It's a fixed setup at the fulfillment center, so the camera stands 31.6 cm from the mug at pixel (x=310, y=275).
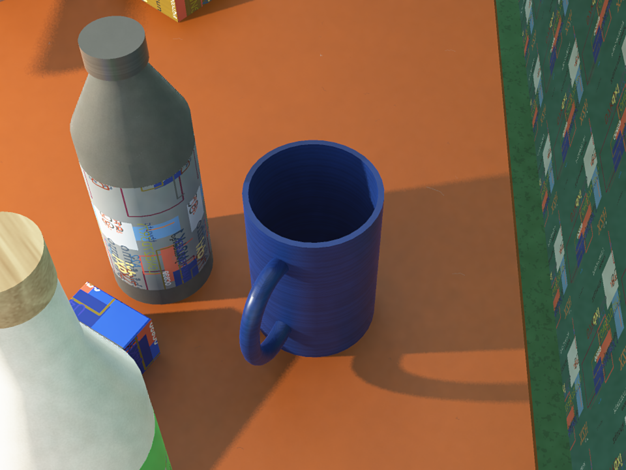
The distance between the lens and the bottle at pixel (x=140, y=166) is 31 cm.
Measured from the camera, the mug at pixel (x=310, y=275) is 31.6 cm away.
